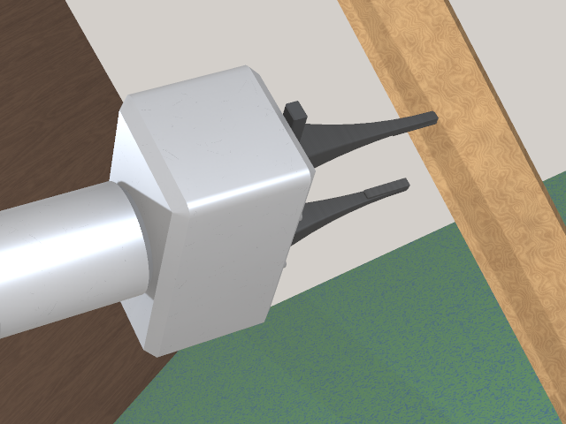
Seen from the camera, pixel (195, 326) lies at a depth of 58.5 centimeters.
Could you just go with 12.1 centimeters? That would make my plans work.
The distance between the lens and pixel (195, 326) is 58.5 centimeters.
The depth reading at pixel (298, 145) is 53.9 centimeters.
